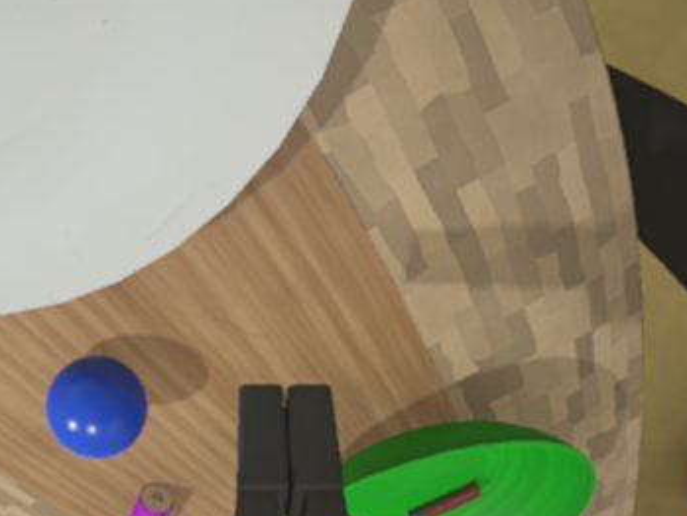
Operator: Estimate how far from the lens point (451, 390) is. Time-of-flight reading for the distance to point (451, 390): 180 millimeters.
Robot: The camera sees point (451, 390) at a depth of 180 millimeters.
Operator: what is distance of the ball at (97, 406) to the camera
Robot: The camera is separated from the ball at (97, 406) by 122 millimeters.
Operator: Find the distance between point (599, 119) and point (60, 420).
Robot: As the crow flies, point (599, 119) to point (60, 420) is 167 millimeters.
